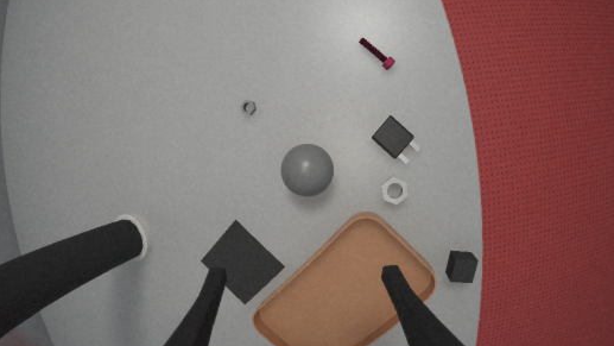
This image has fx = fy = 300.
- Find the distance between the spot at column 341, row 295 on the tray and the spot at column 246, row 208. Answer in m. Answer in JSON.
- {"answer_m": 0.191}
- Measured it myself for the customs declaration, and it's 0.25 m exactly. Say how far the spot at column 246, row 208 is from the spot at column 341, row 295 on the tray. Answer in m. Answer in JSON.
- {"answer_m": 0.25}
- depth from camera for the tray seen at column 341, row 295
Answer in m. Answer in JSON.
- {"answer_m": 0.55}
